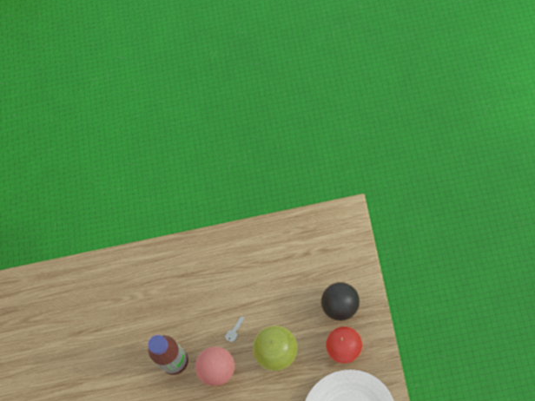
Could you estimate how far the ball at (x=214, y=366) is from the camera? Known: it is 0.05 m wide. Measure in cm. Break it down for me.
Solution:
True span: about 5.0 cm (as stated)
Endpoints: (195, 366), (234, 366)
Apparent span = 234 - 195 = 39 px
Focal length: about 940 px
Depth = focal length * true span / apparent span = 940 * 5.0 / 39 = 120.5 cm
